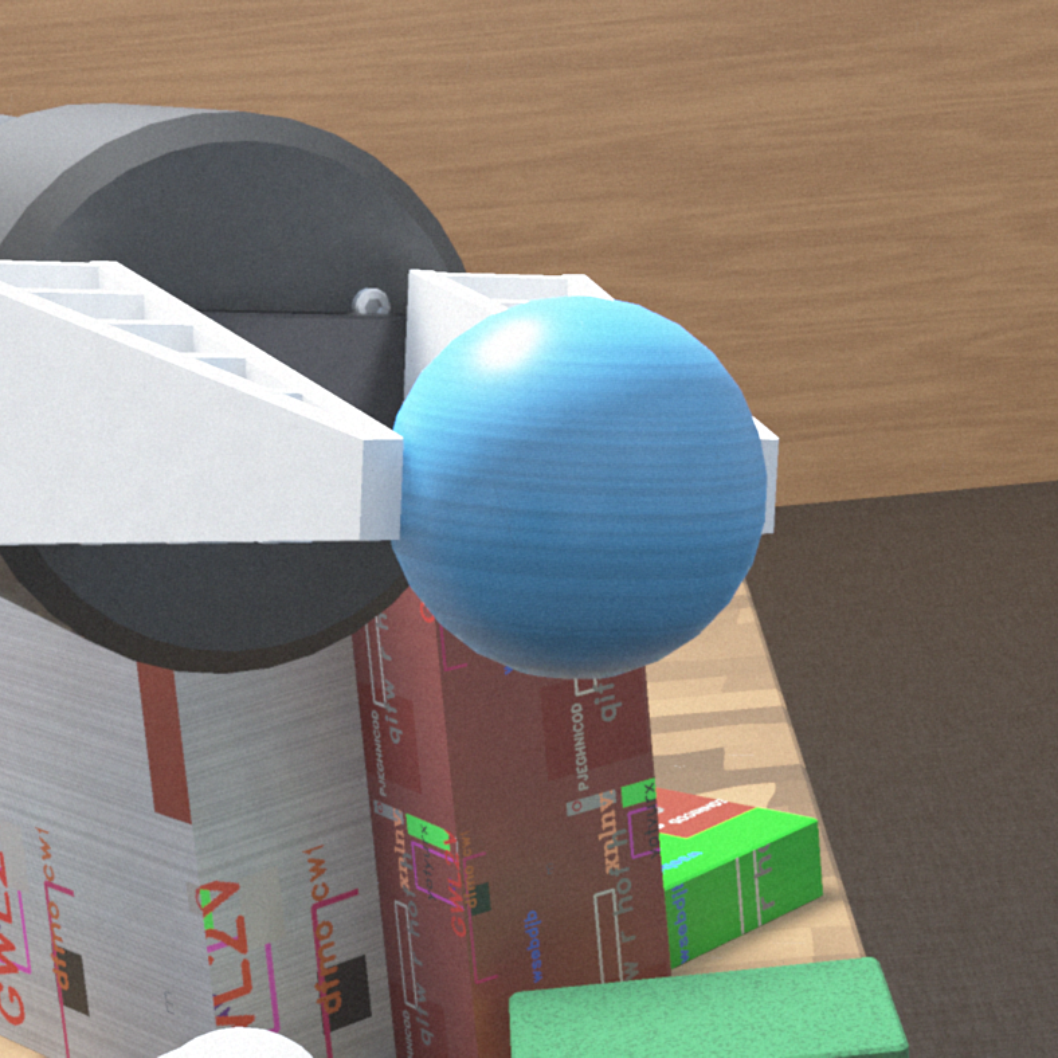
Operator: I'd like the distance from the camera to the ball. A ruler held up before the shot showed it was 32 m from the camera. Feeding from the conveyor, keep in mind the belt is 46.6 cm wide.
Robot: It looks closer to 31.7 cm, so I'd double-check that 32 m.
